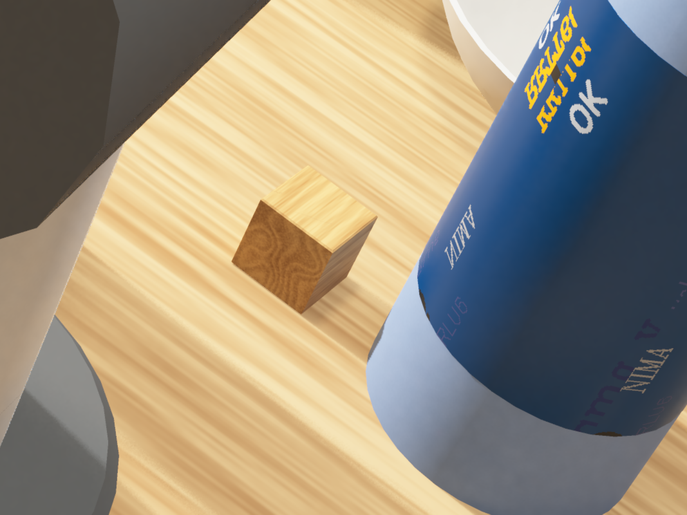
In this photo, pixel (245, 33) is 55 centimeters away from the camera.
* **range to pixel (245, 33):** 55 centimeters.
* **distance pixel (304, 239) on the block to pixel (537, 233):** 7 centimeters.
